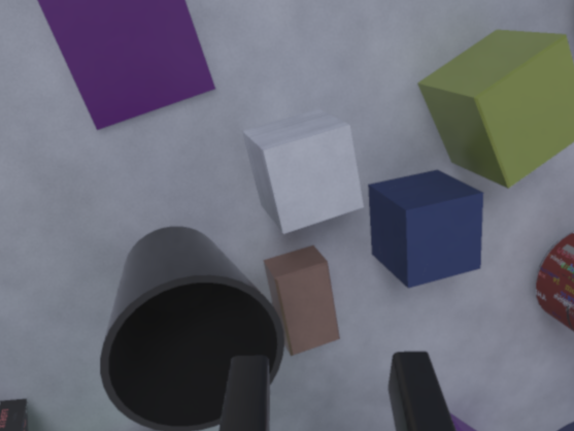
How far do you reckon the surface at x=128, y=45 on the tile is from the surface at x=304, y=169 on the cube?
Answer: From the surface at x=128, y=45 on the tile to the surface at x=304, y=169 on the cube it is 0.092 meters.
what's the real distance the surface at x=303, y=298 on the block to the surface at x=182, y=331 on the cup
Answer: Measured in 3D, the distance from the surface at x=303, y=298 on the block to the surface at x=182, y=331 on the cup is 0.063 meters.
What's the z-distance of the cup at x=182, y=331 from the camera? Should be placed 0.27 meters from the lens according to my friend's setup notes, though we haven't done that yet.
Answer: The range from the camera to the cup at x=182, y=331 is 0.275 meters.
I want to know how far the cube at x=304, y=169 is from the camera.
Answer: The distance from the camera to the cube at x=304, y=169 is 0.242 meters.
